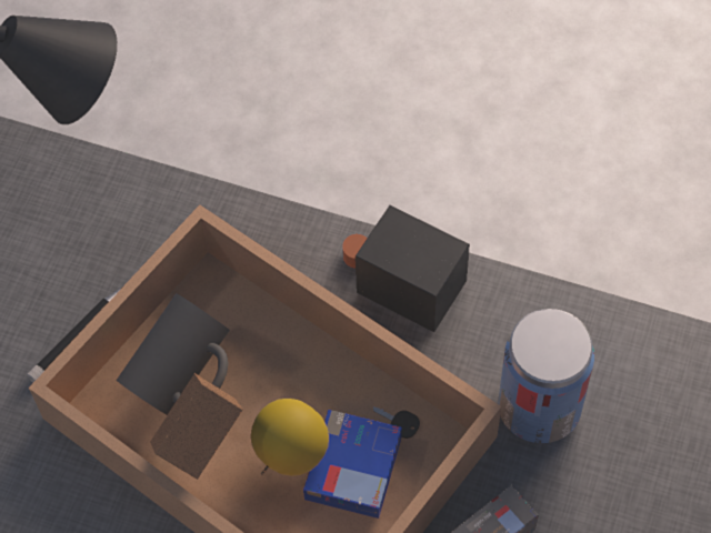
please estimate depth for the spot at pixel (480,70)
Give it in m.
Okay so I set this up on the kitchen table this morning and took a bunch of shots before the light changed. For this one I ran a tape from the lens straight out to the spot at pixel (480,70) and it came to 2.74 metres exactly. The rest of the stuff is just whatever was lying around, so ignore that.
2.74
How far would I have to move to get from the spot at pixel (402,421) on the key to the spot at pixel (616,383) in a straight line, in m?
0.22
